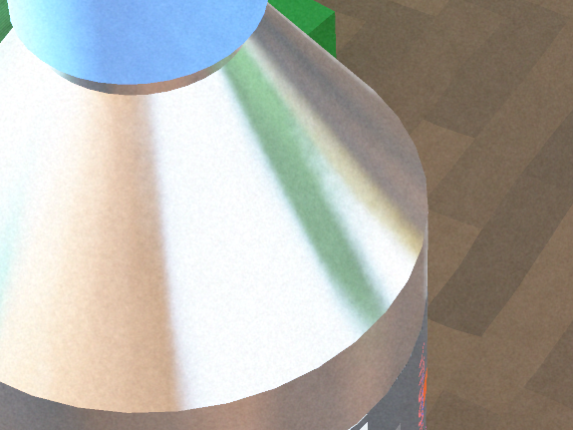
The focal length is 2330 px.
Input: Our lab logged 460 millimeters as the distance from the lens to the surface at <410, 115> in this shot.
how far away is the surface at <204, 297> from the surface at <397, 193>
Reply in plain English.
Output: Straight line: 32 millimeters.
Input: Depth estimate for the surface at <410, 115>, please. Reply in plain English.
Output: That's 460 millimeters.
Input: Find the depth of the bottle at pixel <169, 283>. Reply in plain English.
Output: 268 millimeters from the camera.
